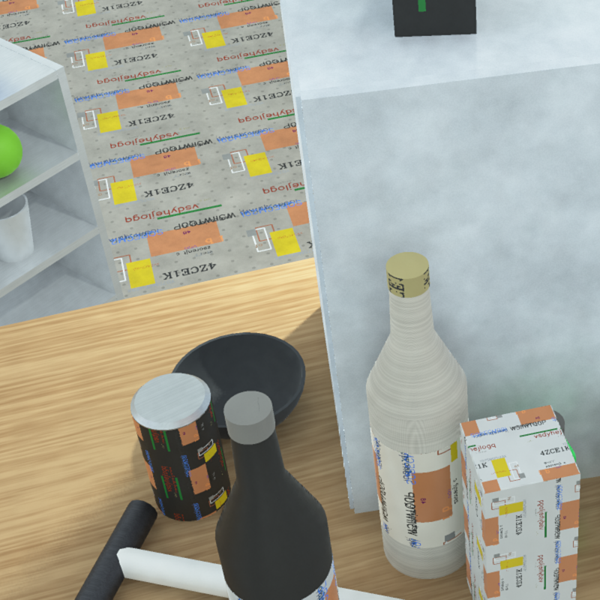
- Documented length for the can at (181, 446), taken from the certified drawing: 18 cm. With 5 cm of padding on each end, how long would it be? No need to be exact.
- 28 cm
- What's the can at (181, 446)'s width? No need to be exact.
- 9 cm
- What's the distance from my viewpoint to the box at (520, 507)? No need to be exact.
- 126 cm
